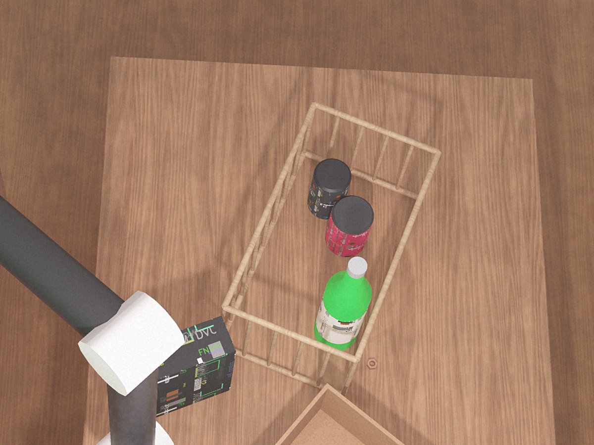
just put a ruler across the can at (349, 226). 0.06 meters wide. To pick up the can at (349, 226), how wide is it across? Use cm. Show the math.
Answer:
Real size ≈ 6.0 cm (as stated)
There's nothing to calculate: the width is 6.0 cm.
